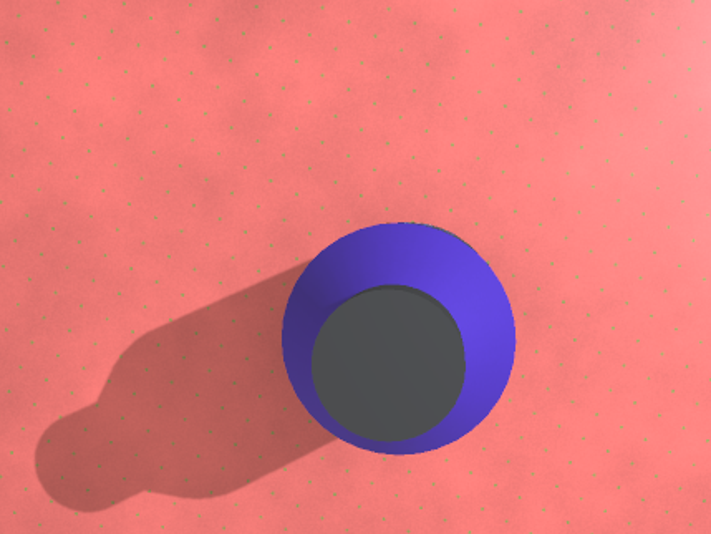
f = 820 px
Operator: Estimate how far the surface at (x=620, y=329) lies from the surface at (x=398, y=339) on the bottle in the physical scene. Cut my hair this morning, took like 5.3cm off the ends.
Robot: Around 13.1cm
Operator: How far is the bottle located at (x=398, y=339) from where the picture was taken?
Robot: Around 15.8cm
